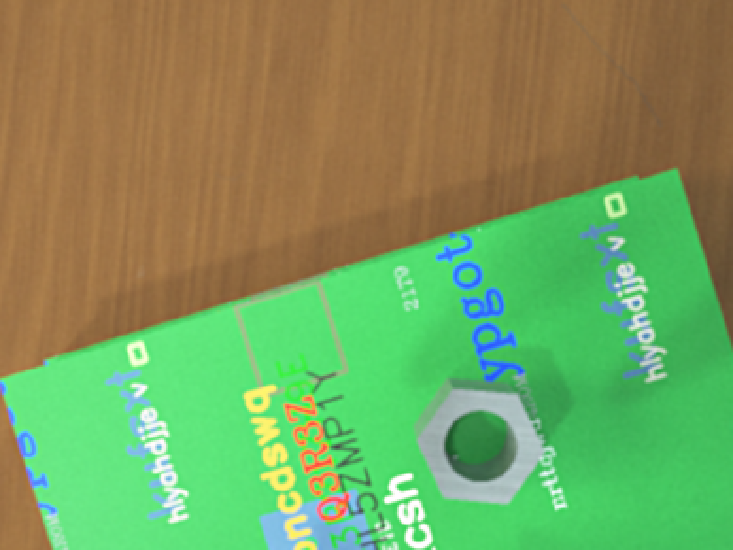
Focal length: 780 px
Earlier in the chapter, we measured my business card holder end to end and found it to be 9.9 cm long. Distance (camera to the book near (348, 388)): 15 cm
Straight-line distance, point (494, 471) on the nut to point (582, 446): 1.9 cm.
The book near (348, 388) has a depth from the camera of 15 cm.
